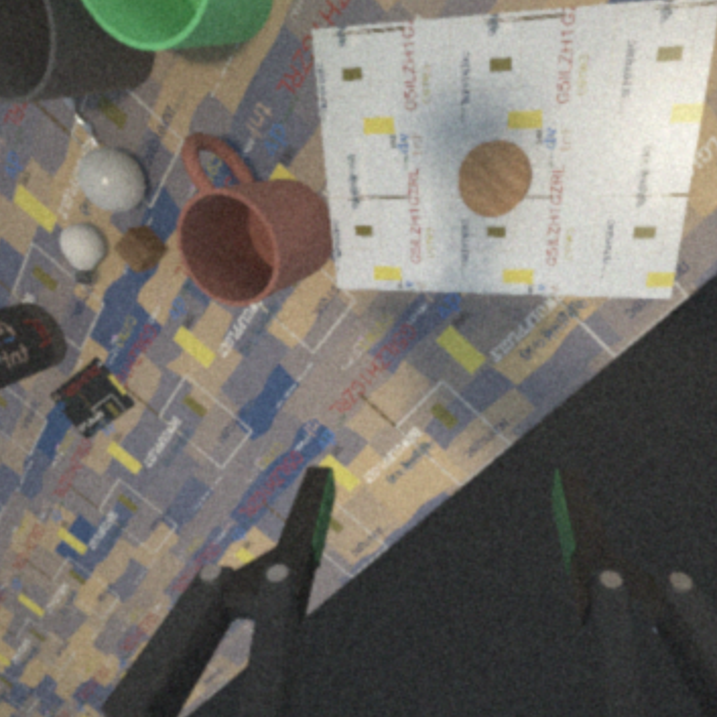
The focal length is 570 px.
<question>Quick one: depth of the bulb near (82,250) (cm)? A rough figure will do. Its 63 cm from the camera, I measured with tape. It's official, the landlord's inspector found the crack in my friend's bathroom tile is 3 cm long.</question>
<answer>63 cm</answer>
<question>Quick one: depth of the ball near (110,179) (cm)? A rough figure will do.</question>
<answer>57 cm</answer>
